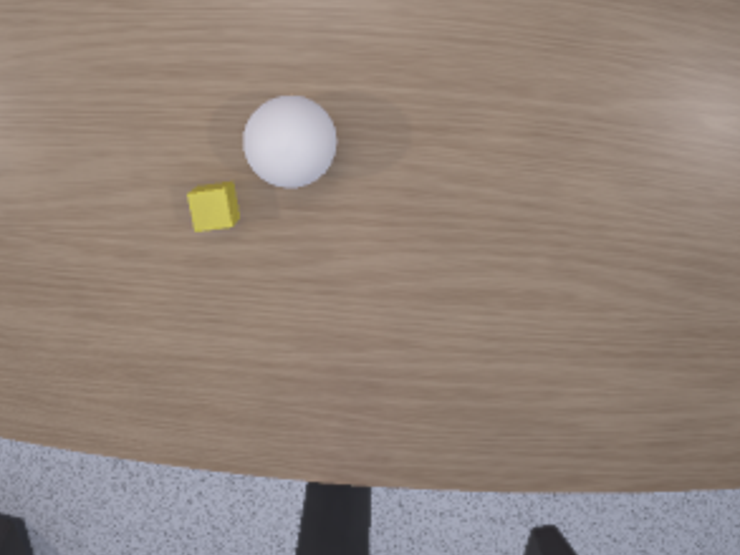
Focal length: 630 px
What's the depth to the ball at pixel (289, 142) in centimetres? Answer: Around 36.5 centimeters
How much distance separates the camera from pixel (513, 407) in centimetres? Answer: Around 49.3 centimeters
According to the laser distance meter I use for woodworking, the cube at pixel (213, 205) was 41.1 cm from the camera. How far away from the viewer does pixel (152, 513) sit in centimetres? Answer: Around 130.1 centimeters
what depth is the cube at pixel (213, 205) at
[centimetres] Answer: 41.1 centimeters
